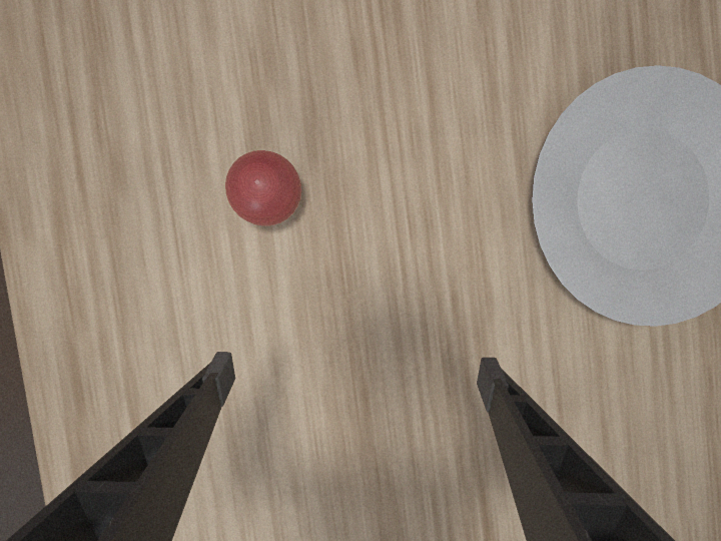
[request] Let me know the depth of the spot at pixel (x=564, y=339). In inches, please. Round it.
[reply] 10 in.
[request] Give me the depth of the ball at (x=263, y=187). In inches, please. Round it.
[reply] 8 in.
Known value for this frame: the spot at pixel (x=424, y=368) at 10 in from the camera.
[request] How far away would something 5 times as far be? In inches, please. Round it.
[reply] 50 in.
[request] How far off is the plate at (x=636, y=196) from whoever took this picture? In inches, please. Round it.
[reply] 10 in.
